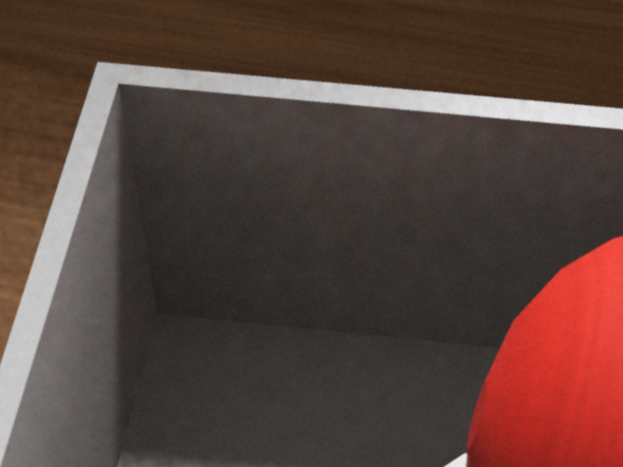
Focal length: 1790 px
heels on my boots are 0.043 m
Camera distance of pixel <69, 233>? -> Approximately 0.321 m.
